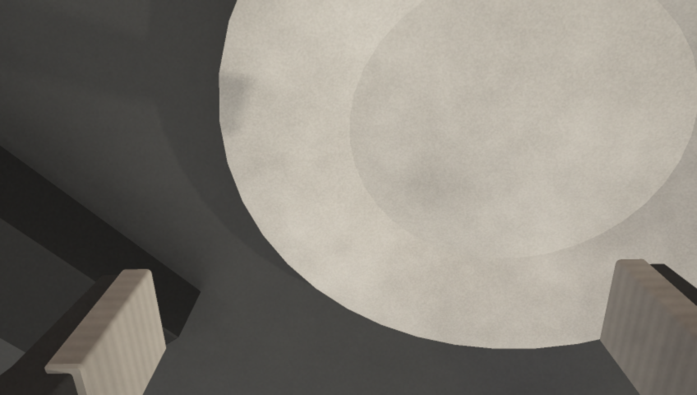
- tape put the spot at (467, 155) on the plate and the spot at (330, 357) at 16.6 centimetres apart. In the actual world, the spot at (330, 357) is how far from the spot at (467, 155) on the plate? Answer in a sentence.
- The distance from the spot at (467, 155) on the plate to the spot at (330, 357) is 16.6 centimetres.
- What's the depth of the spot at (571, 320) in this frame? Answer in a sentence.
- The camera is separated from the spot at (571, 320) by 23.5 centimetres.
